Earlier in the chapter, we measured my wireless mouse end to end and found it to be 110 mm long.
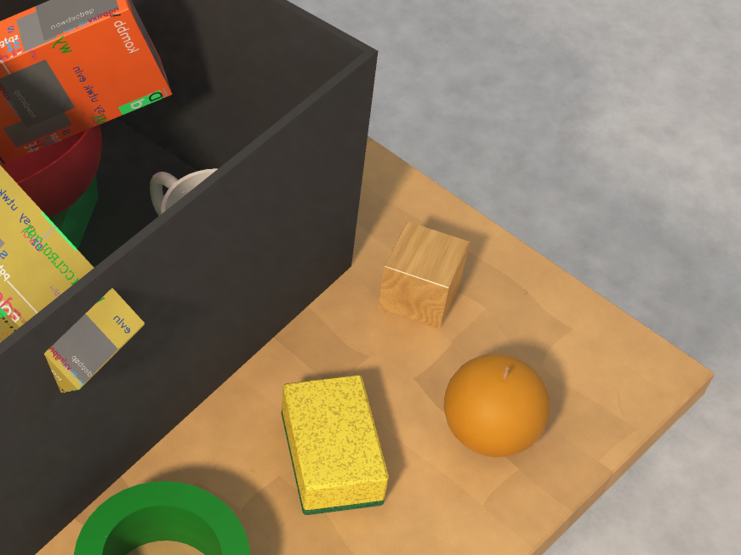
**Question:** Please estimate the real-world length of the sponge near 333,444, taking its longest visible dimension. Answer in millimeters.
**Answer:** Approximately 93 mm

